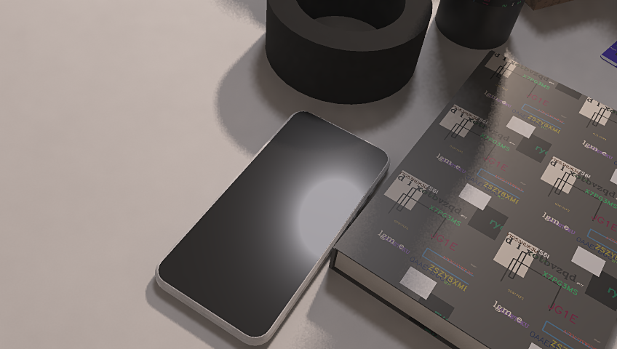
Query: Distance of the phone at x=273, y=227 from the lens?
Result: 33.8 centimeters
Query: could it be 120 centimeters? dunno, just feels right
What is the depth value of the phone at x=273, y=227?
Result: 33.8 centimeters
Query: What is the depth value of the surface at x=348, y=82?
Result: 39.4 centimeters
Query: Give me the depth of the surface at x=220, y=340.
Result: 30.4 centimeters
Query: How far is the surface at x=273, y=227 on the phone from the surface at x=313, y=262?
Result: 3.1 centimeters
